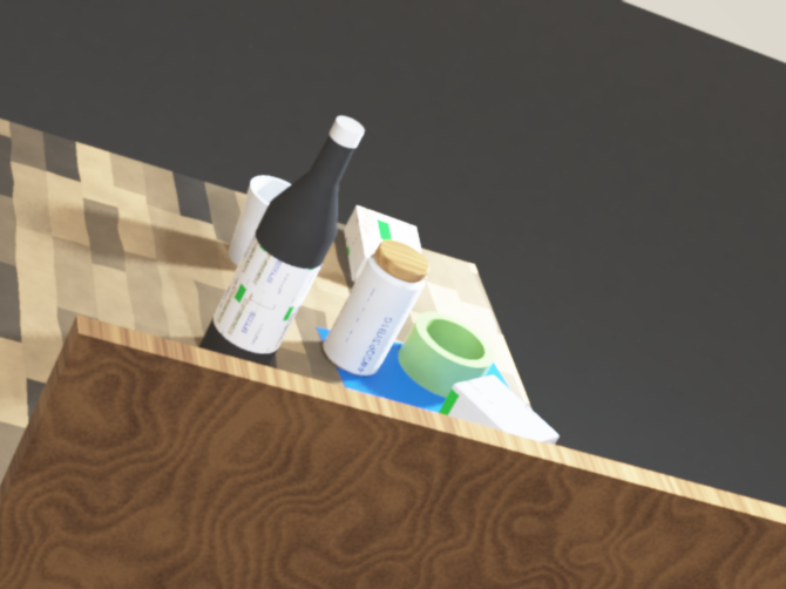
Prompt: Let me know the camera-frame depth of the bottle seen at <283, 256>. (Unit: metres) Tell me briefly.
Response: The depth is 2 meters.

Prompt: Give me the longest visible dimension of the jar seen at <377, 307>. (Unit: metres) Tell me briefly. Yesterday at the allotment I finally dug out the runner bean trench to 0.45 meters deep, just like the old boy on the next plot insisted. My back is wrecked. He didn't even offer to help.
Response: Roughly 0.16 meters.

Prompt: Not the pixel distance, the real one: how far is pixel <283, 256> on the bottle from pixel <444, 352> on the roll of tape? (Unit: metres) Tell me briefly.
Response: About 0.3 meters.

